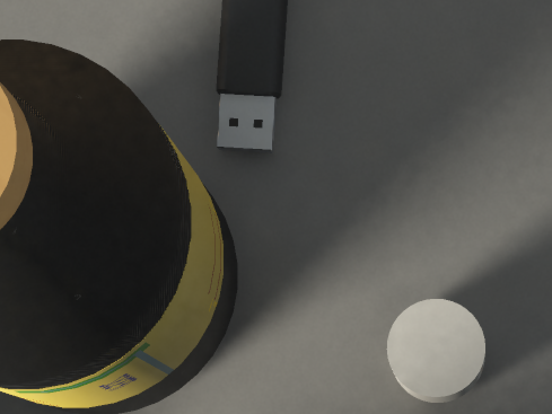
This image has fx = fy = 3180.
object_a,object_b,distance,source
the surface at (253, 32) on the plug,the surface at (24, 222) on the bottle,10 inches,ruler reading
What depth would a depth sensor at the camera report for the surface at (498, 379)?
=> about 33.4 inches
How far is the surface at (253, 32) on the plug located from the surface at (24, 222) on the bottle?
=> 10 inches
